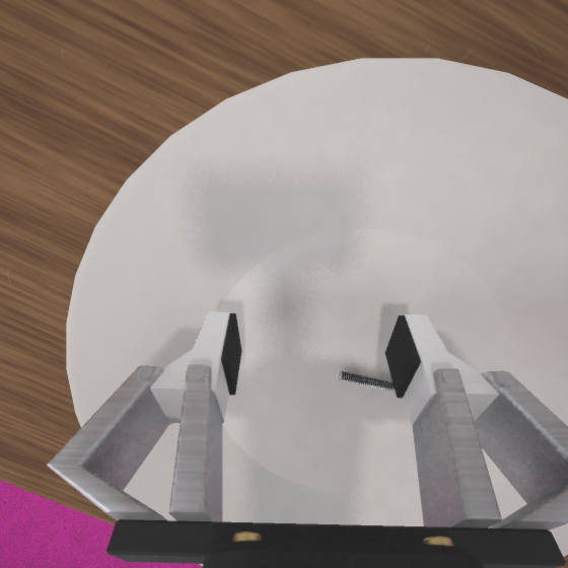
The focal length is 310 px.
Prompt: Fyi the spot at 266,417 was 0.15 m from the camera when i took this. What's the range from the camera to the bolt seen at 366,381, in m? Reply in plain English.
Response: That's 0.136 m.

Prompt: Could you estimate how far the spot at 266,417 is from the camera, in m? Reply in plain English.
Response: I'll go with the given 0.15 m.

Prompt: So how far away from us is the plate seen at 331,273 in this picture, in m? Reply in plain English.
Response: The camera is 0.128 m from the plate seen at 331,273.

